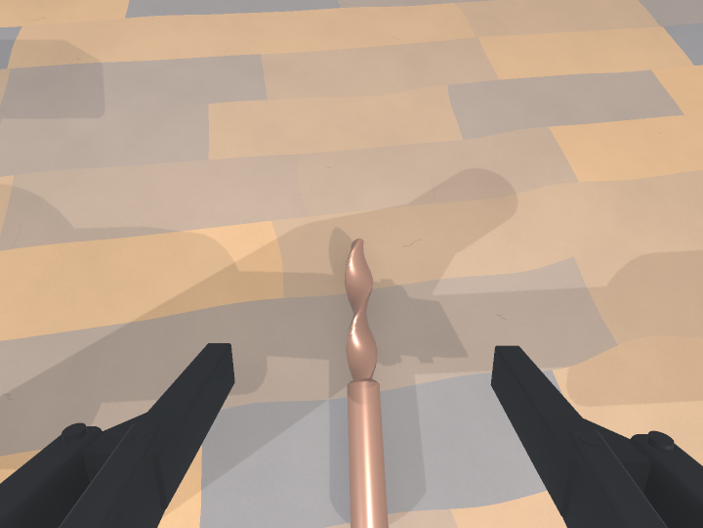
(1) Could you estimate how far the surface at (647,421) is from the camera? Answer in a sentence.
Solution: Relative to the camera, the surface at (647,421) sits at a depth of 5.7in.
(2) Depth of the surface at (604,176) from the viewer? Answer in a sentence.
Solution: Measured from the camera, the surface at (604,176) is 7.9in away.
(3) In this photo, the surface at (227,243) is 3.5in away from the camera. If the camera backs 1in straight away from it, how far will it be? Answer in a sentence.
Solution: It works out to 4.5in.
